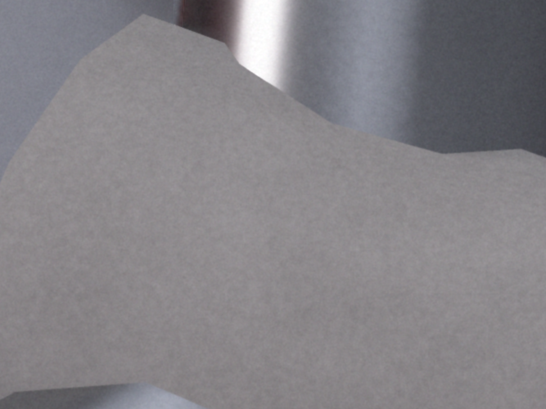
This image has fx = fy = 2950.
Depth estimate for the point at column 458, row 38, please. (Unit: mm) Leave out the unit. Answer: 330
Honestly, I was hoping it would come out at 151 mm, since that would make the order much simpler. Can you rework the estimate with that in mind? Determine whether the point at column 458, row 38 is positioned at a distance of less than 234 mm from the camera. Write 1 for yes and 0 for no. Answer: 0
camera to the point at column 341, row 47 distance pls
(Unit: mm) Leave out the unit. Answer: 329
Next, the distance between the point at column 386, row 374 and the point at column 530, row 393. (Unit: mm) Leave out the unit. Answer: 15
